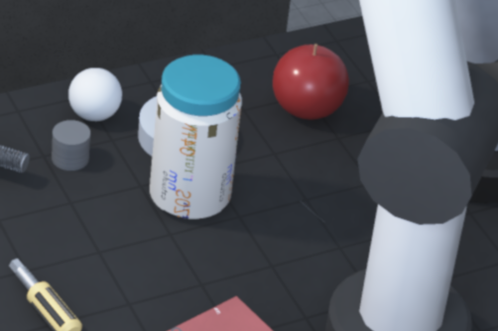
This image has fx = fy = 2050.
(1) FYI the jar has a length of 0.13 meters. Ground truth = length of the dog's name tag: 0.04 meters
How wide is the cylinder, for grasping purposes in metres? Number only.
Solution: 0.03
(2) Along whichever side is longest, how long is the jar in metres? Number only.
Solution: 0.13
